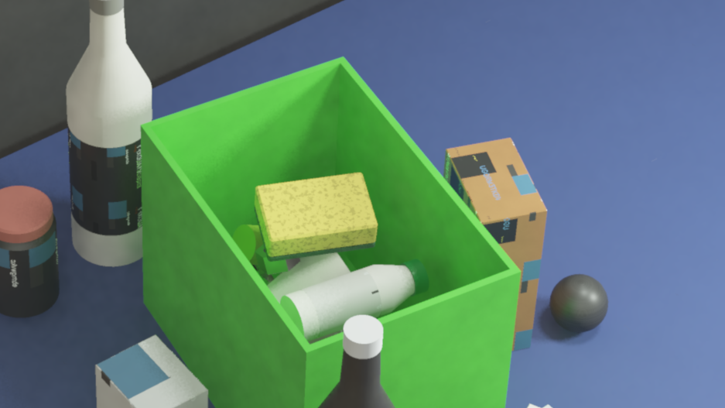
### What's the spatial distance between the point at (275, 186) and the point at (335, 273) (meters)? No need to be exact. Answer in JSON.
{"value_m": 0.1}

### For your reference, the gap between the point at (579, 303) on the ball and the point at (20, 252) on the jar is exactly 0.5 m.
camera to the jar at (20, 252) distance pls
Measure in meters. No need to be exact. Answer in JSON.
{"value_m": 2.4}

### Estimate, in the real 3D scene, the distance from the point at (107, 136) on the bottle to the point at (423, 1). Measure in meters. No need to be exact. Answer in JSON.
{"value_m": 0.5}

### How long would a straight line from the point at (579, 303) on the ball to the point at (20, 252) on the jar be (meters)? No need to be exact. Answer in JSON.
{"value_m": 0.5}

